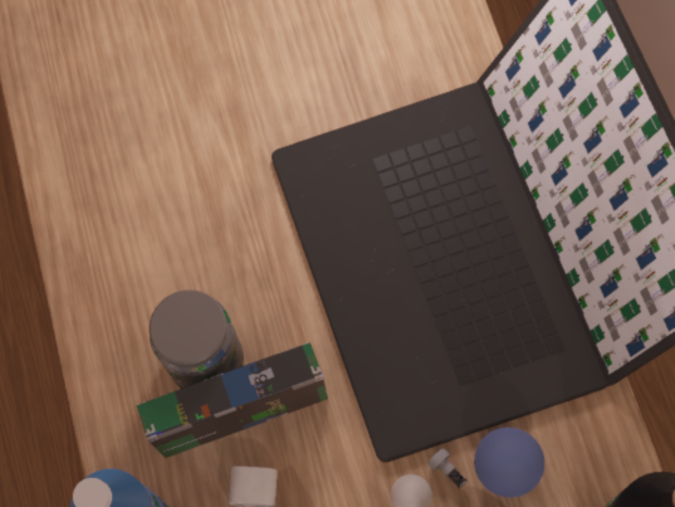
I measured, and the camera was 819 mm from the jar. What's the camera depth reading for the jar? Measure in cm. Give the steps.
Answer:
Depth ≈ 81.9 cm (your figure)
No estimate is needed, so the answer is 81.9 cm.
